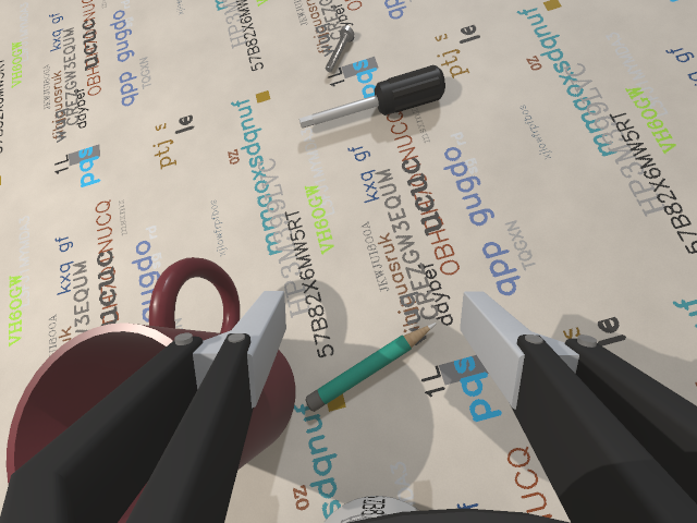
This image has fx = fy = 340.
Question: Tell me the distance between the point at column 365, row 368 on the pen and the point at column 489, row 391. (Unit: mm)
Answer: 76 millimeters

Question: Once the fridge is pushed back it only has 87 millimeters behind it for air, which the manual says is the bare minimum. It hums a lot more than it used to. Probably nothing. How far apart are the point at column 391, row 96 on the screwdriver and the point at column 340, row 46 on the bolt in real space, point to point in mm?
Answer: 74 millimeters

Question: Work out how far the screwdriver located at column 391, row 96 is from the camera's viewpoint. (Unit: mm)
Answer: 242 millimeters

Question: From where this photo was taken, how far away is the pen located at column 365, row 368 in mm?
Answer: 208 millimeters

